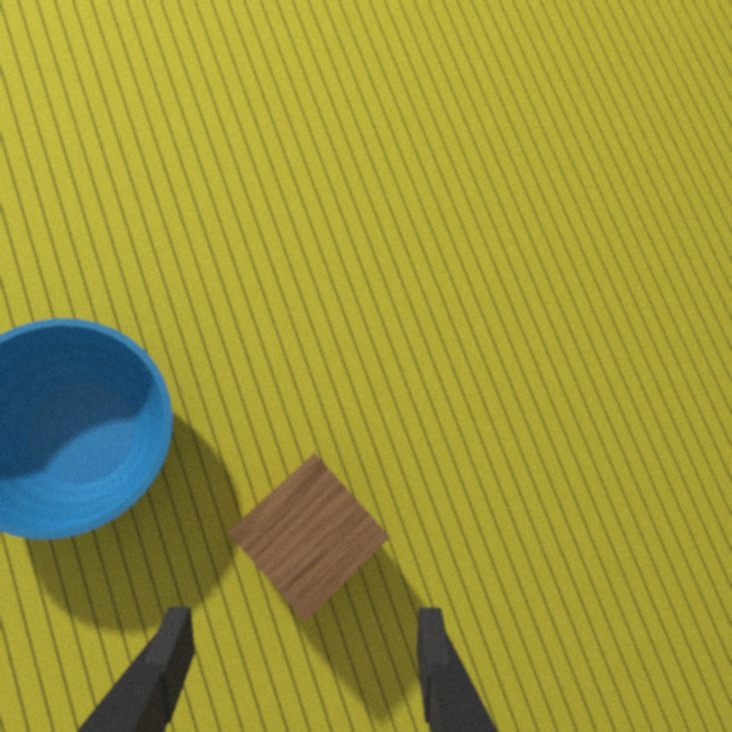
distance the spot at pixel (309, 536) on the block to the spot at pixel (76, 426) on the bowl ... 11.4 centimeters
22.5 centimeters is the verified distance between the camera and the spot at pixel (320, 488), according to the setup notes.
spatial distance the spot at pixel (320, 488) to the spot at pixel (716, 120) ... 31.9 centimeters
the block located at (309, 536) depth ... 22.1 centimeters
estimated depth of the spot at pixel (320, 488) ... 22.5 centimeters
